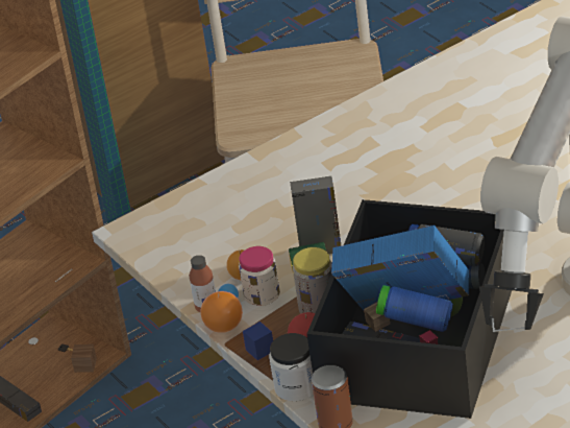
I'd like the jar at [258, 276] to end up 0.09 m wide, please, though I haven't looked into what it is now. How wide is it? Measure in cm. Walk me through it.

Distance ≈ 445.4 cm
Edges: (240, 278), (276, 273)
Span in the image = √((276 - 240)² + (278 - 273)²) = 36 px
Focal length ≈ 2250 px
Actual span = distance · span in the image / focal length = 445.4 · 36 / 2250 = 7.1 cm
